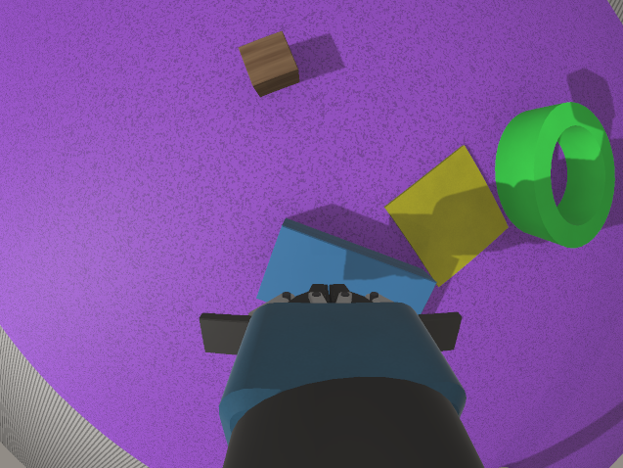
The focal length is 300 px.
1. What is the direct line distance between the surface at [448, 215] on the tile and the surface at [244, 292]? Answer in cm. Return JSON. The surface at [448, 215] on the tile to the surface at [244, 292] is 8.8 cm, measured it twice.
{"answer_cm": 8.8}
